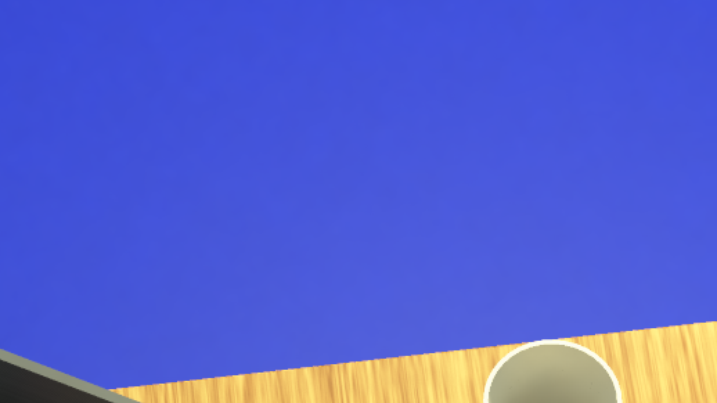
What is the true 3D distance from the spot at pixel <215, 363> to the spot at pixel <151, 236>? Around 0.15 meters, point to point.
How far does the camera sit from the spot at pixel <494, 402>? Roughly 2.25 meters from the viewpoint.
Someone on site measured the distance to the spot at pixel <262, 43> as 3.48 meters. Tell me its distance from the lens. It's 3.48 meters.
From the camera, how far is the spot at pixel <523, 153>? 3.41 meters.
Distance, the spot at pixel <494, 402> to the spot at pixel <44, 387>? It comes to 0.28 meters.
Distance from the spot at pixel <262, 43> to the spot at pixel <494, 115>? Straight line: 0.24 meters.
